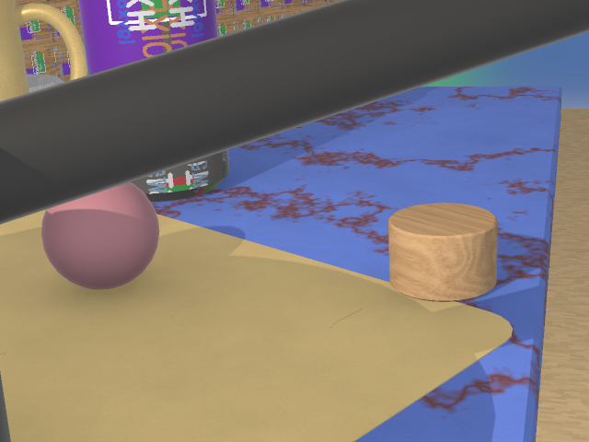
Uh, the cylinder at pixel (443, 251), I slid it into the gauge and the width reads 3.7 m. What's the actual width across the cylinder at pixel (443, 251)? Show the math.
3.7 m can't be right, so I'll go by the picture.
Distance from the camera: about 30.3 cm
Edge pixels: (389, 252), (496, 252)
Apparent span = 496 - 389 = 107 px
Focal length: about 870 px
Physical span = distance from the camera * apparent span / focal length = 30.3 * 107 / 870 = 3.7 cm
